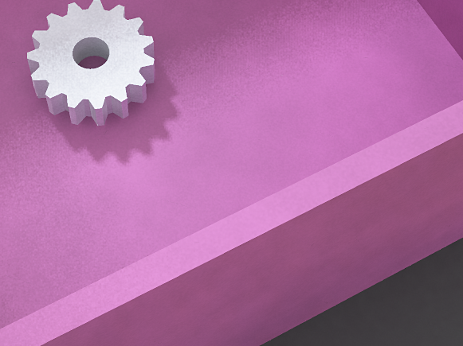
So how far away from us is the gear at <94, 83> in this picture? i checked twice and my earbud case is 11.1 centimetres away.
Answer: Approximately 34.4 centimetres.
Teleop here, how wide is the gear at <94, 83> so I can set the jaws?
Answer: 4.6 centimetres, roughly.
